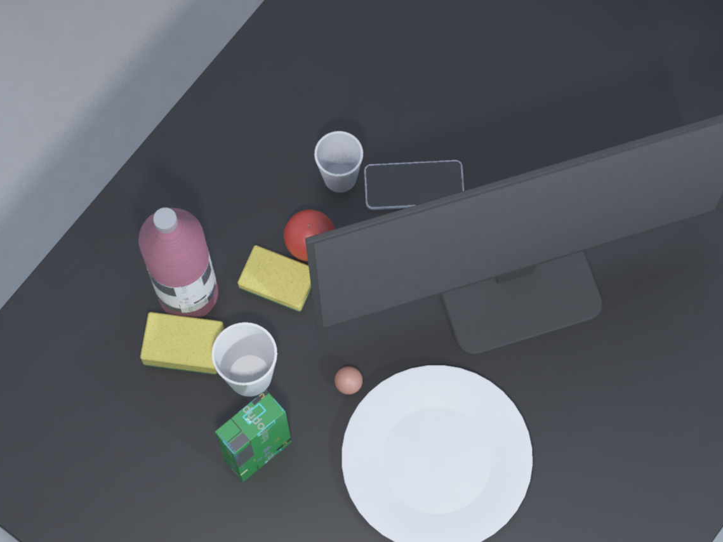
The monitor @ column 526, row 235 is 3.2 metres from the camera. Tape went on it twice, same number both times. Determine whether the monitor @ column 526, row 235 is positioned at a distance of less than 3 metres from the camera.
nope
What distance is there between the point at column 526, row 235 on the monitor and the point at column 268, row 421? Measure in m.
0.5 metres
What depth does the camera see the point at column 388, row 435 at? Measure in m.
3.4 metres
